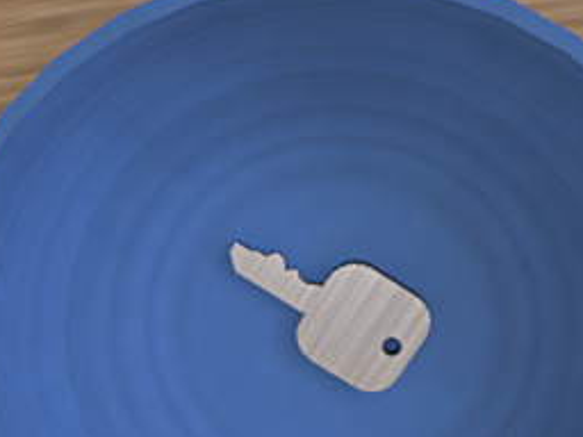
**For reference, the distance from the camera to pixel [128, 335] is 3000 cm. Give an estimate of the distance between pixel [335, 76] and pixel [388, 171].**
That's roughly 2.4 cm.

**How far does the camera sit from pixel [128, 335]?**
About 22.6 cm, going by the photo. Is 3000 cm a typo?

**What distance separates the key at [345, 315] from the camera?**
22.1 cm from the camera.

